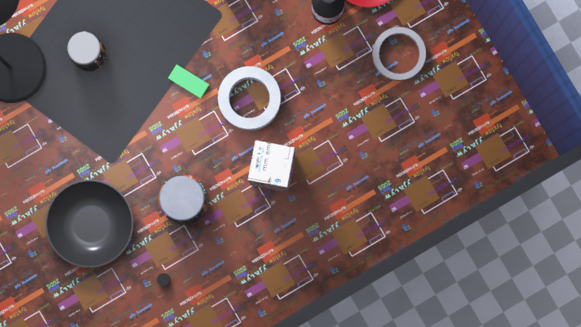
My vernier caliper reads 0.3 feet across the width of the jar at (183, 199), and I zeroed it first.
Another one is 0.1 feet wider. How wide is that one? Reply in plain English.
It works out to 0.4 feet.
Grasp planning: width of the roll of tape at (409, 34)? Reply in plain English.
0.3 feet wide.
